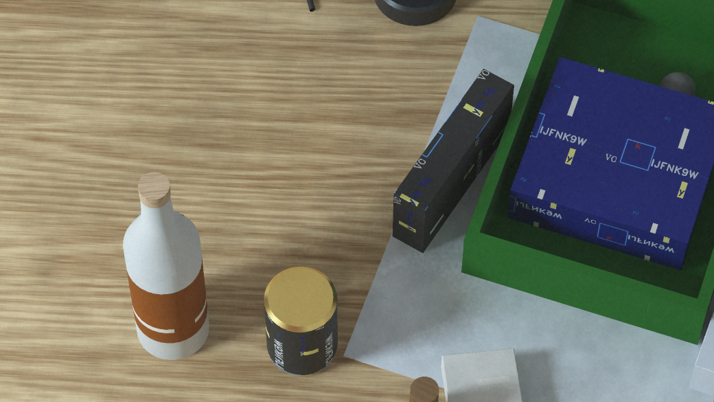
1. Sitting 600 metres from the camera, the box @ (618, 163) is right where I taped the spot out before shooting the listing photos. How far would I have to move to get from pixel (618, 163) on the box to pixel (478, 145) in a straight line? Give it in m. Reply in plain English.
I'd say 0.15 metres.
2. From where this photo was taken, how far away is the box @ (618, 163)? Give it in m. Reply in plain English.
Roughly 2.7 metres. The 600 metres figure must have the wrong number or unit.
